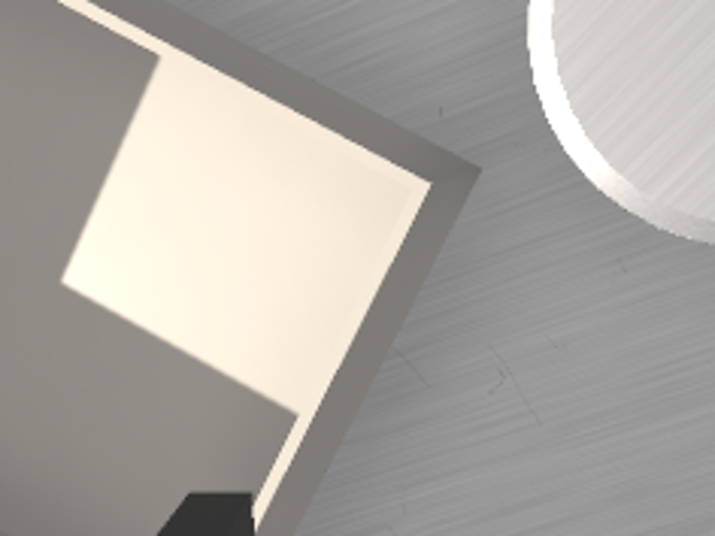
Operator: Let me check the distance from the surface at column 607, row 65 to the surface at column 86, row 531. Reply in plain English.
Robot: roughly 23.8 cm
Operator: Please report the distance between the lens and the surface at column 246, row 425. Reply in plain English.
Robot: Depth: 28.1 cm.
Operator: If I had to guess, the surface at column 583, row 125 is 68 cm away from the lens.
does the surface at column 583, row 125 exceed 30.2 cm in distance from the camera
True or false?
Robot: false
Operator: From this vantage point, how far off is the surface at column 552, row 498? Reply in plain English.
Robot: That's 26.2 cm.
